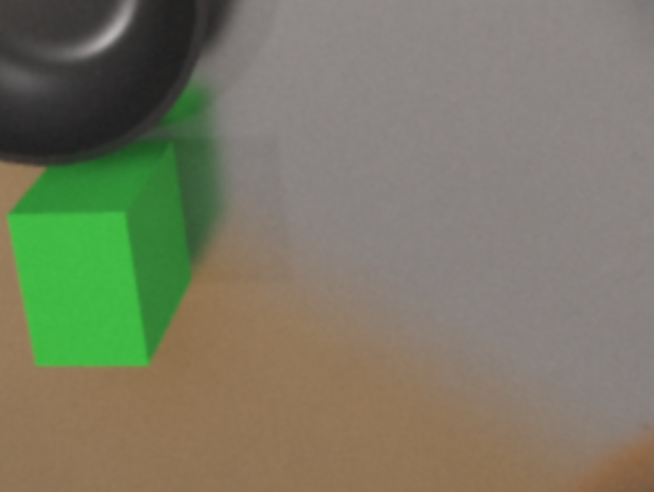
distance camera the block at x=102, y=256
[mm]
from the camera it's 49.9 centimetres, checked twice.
499 mm.
